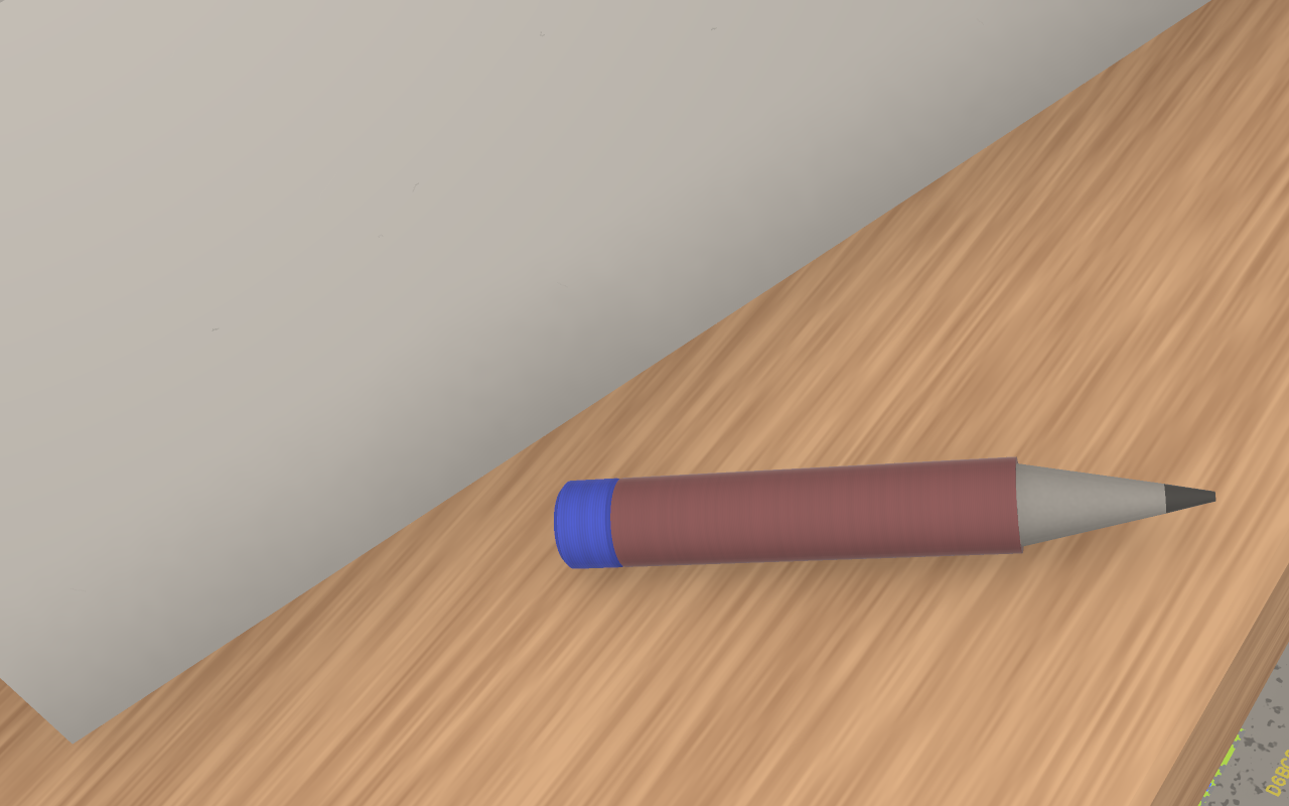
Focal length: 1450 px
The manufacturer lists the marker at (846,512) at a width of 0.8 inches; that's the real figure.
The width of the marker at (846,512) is 0.8 inches.
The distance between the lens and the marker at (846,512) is 12.3 inches.
